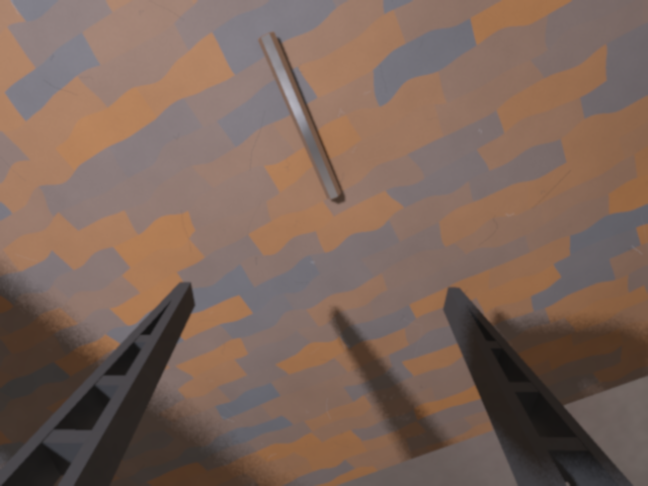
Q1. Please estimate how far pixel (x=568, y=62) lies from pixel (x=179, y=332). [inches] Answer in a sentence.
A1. Going straight from pixel (x=568, y=62) to pixel (x=179, y=332) covers 7.5 inches.

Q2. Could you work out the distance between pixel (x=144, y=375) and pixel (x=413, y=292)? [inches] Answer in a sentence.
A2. The straight-line distance between pixel (x=144, y=375) and pixel (x=413, y=292) is 6.2 inches.

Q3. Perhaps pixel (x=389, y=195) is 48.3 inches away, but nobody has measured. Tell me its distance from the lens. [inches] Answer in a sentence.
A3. Seen from the camera, pixel (x=389, y=195) lies at a depth of 7.2 inches.

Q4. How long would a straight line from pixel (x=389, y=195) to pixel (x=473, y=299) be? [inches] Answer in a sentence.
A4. From pixel (x=389, y=195) to pixel (x=473, y=299) it is 3.3 inches.

